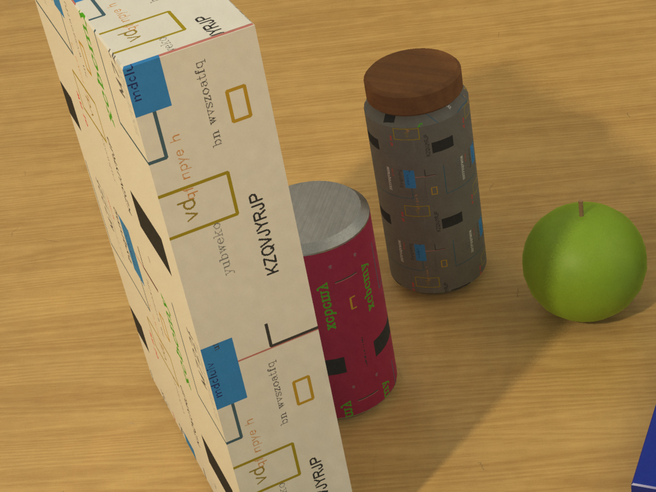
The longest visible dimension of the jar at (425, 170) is 15 centimeters.
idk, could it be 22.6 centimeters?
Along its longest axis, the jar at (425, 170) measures 15 centimeters.
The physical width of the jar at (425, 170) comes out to 5.9 centimeters.
